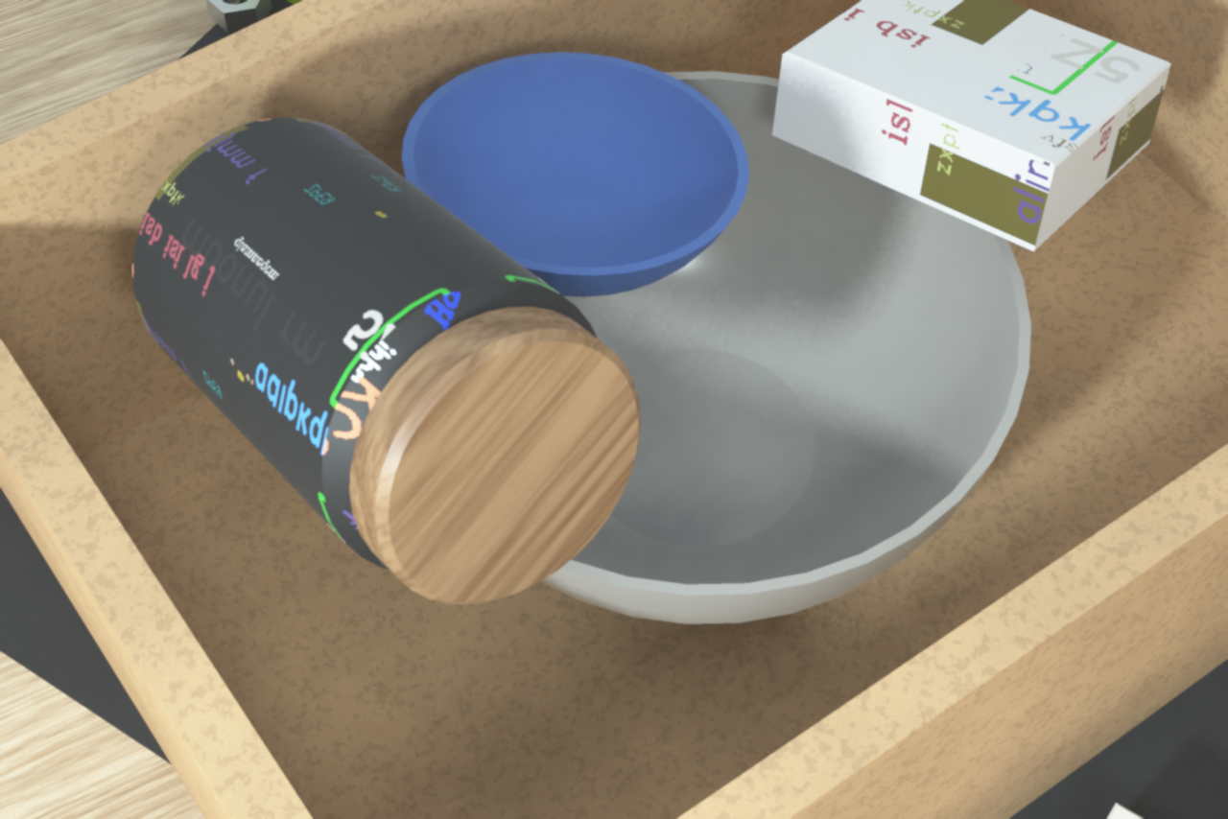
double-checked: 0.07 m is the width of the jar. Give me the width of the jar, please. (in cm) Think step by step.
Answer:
Actual size ≈ 7.0 cm (as stated)
There's nothing to calculate: the width is 7.0 cm.
